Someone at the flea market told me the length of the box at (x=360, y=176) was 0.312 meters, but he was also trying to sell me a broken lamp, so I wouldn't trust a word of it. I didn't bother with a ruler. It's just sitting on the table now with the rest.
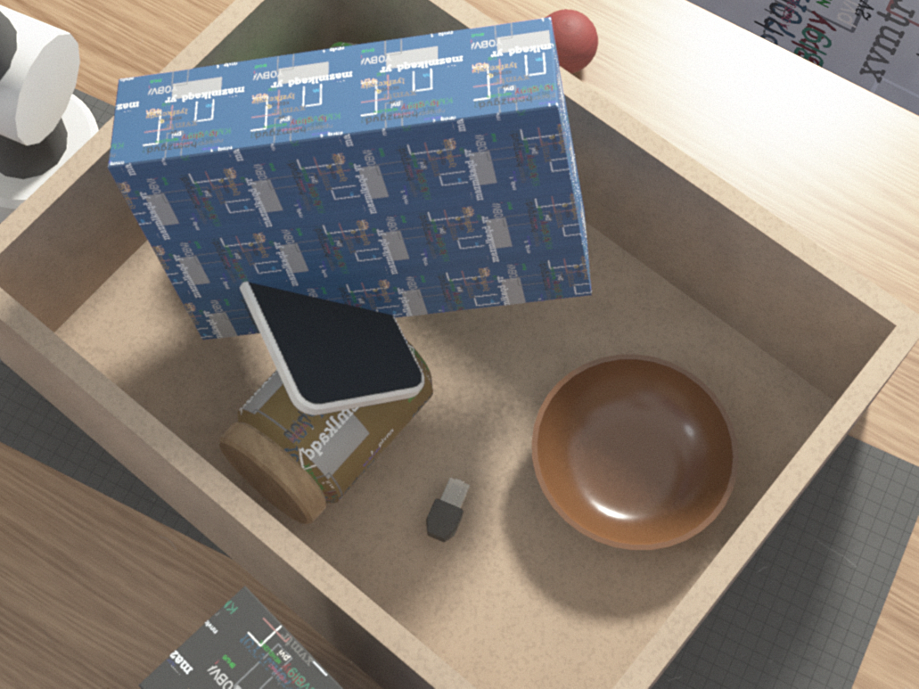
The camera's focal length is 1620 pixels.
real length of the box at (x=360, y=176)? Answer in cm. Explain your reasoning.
Depth ≈ 77.9 cm
Opposite edges: (136, 218), (574, 155)
Apparent size = √((574 - 136)² + (218 - 155)²) = 443 px
True size = depth × apparent size / focal length = 77.9 × 443 / 1620 = 21.3 cm
